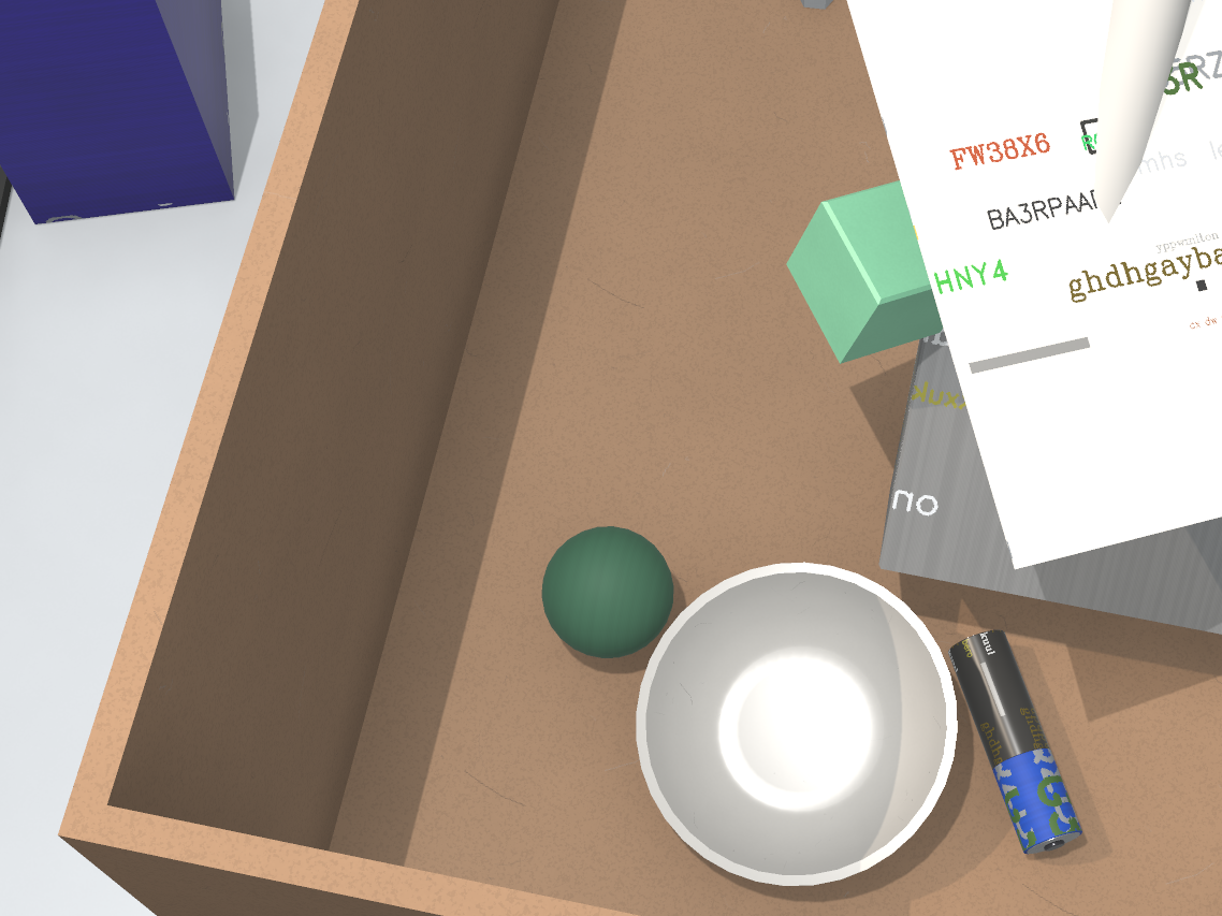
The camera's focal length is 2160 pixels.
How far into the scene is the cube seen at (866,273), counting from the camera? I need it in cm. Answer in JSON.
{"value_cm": 56.2}
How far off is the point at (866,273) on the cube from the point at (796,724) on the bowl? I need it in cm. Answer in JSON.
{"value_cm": 15.4}
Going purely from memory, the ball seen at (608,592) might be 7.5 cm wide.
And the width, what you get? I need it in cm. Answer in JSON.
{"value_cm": 3.9}
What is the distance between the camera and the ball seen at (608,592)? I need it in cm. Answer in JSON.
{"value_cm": 63.2}
